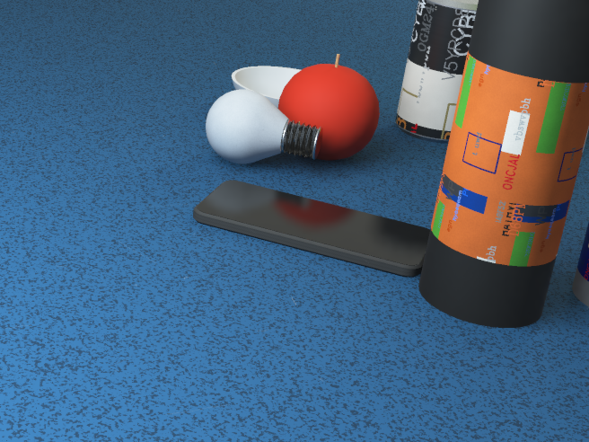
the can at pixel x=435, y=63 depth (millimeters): 986
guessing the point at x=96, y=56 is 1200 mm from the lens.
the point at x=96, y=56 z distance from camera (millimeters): 1102
